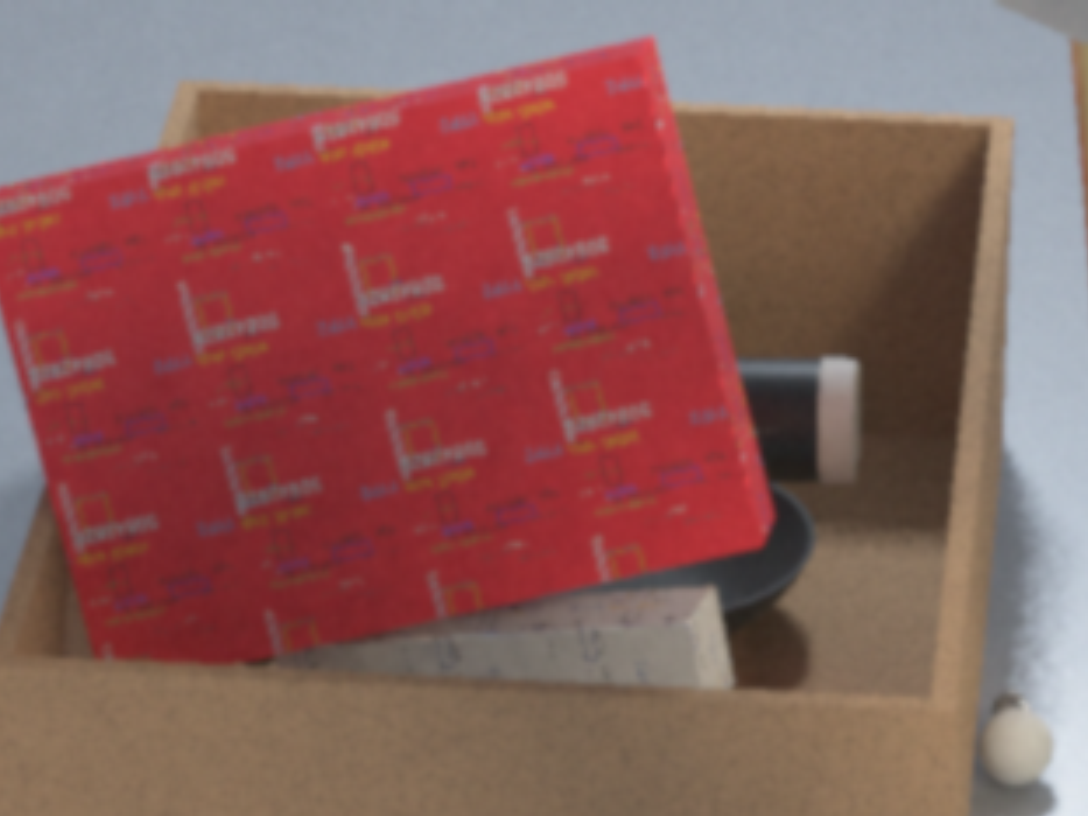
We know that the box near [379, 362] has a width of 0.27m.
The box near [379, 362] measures 0.27m across.
